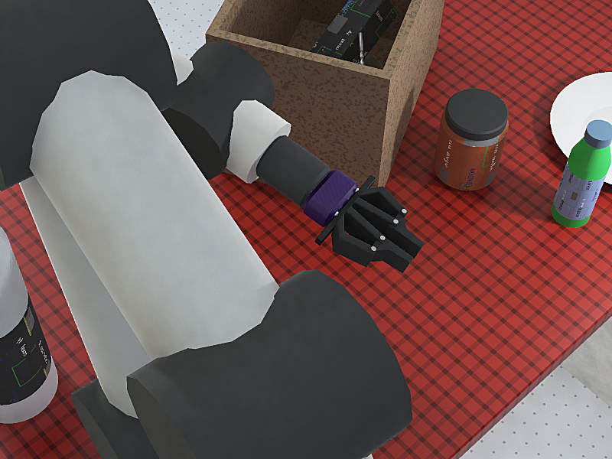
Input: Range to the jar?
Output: About 114.8cm.
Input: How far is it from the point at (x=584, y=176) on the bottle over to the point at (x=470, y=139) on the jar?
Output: I'd say 13cm.
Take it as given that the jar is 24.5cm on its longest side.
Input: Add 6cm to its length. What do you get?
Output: It works out to 30.5cm.
